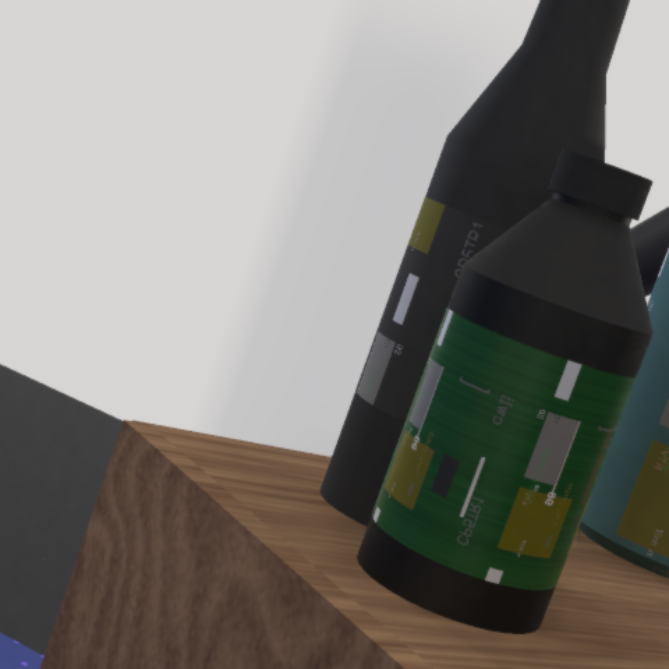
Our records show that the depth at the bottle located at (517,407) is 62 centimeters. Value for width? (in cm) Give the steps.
Depth = 62.0 cm (your figure)
Opposite edges: (429, 354), (617, 424)
Apparent size = √((617 - 429)² + (424 - 354)²) = 201 px
Focal length ≈ 1440 px
True size = depth × apparent size / focal length = 62.0 × 201 / 1440 = 8.7 cm
